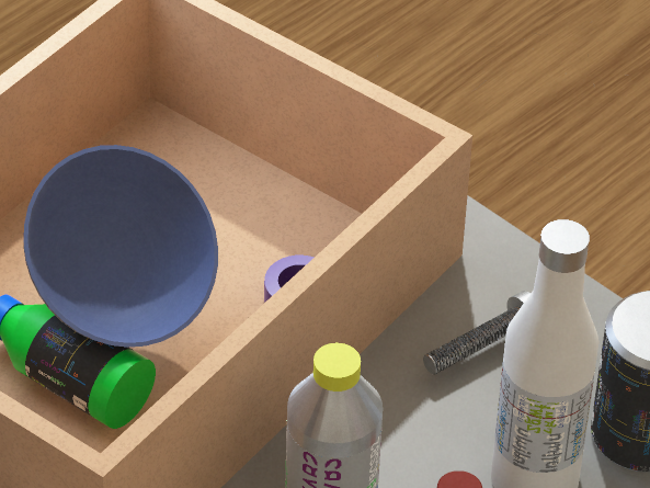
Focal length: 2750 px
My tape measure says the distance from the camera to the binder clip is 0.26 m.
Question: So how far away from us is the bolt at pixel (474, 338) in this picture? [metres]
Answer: The camera is 1.93 m from the bolt at pixel (474, 338).

